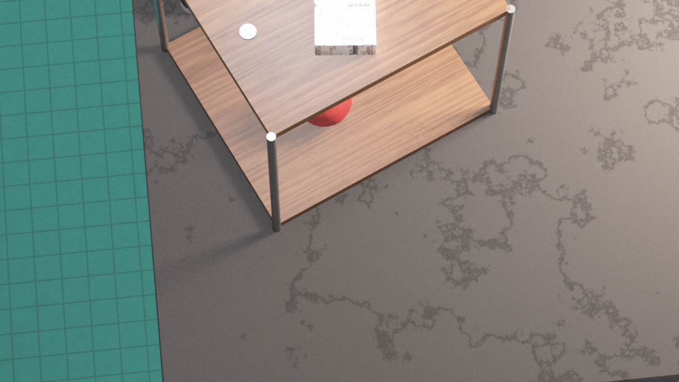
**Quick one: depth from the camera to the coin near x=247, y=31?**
Seen from the camera, the coin near x=247, y=31 lies at a depth of 2.68 meters.

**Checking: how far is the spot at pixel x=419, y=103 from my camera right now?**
The range from the camera to the spot at pixel x=419, y=103 is 2.97 meters.

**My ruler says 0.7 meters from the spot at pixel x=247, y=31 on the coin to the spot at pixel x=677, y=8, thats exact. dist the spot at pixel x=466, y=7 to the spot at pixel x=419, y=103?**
Going straight from the spot at pixel x=466, y=7 to the spot at pixel x=419, y=103 covers 0.3 meters.

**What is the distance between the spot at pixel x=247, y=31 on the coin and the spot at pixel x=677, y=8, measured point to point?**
Measured point to point, the spot at pixel x=247, y=31 on the coin and the spot at pixel x=677, y=8 are 0.7 meters apart.

